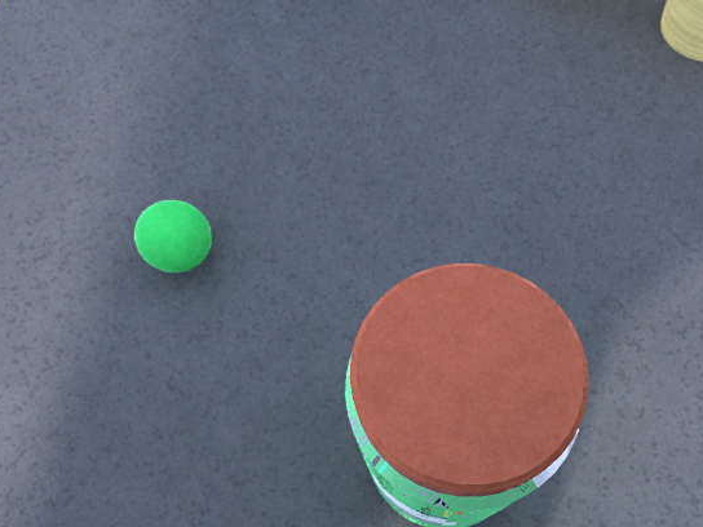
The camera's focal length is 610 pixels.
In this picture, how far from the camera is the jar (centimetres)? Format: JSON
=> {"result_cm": 17.6}
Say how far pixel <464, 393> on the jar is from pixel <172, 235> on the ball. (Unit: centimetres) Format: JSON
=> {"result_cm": 20.7}
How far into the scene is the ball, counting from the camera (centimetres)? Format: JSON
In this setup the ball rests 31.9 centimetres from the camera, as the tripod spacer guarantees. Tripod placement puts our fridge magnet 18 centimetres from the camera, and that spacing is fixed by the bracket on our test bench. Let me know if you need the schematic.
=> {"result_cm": 31.9}
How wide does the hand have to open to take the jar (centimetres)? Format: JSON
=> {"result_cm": 7.5}
